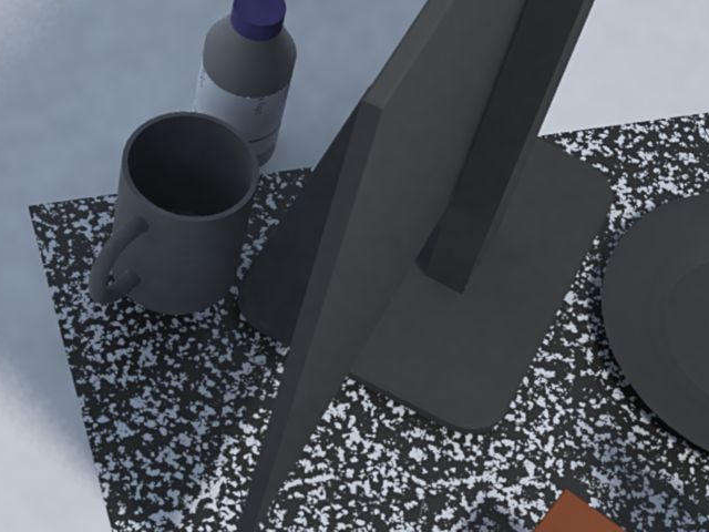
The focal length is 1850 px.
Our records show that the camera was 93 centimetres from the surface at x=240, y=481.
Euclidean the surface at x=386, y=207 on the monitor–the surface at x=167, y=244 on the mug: 24 centimetres
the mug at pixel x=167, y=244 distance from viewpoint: 93 centimetres
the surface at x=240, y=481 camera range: 93 centimetres
